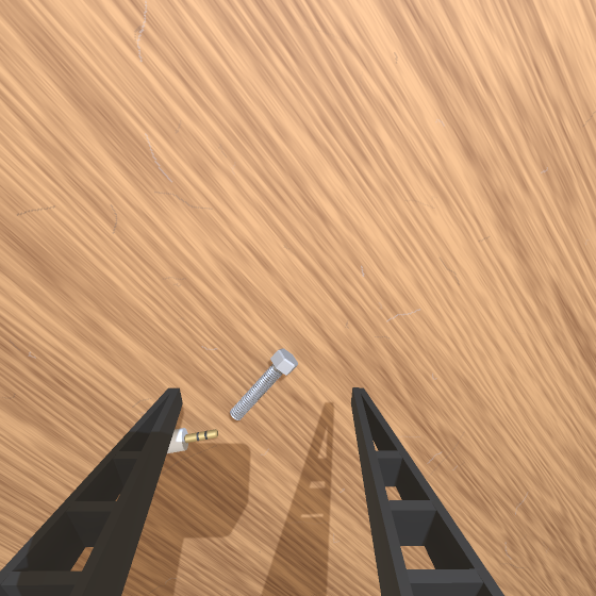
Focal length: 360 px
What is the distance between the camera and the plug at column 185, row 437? ~6 inches.
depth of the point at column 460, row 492 ~7.3 inches.
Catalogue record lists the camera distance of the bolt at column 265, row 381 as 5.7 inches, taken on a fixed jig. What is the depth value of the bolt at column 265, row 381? 5.7 inches.
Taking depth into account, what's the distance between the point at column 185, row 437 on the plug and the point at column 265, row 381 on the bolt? ~1.7 inches.
